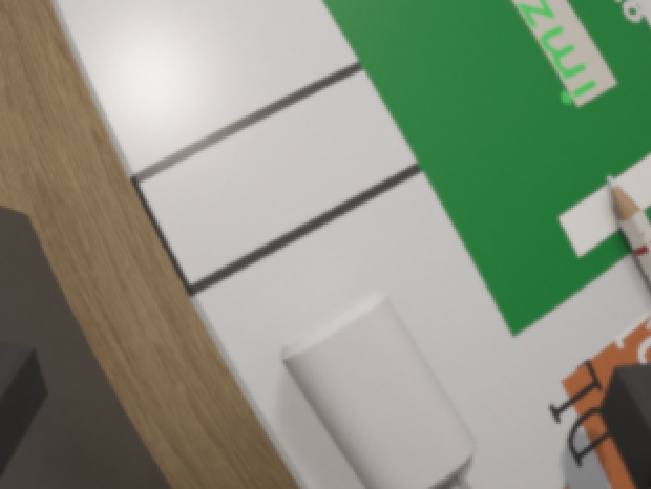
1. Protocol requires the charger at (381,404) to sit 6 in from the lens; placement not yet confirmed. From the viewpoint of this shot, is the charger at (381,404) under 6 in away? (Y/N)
Y
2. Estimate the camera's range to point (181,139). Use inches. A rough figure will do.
Seen from the camera, point (181,139) lies at a depth of 6 in.
